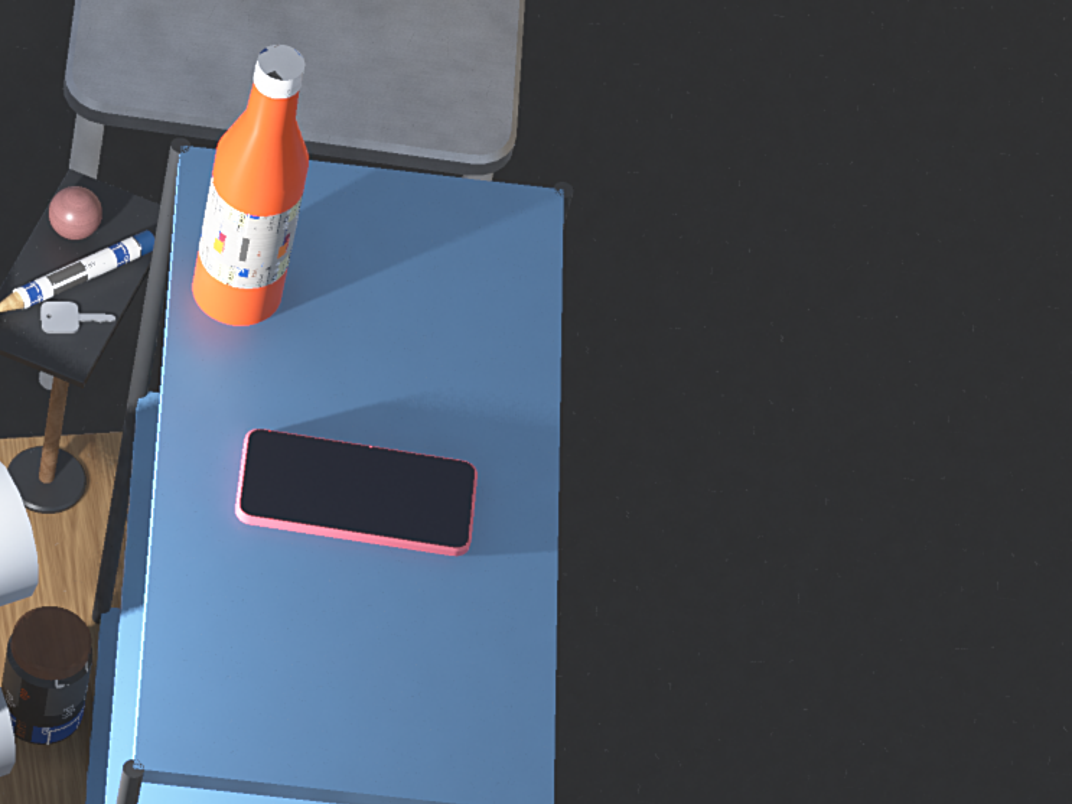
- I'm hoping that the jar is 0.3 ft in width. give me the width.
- roughly 0.2 ft
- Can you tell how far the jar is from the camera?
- roughly 11.8 ft
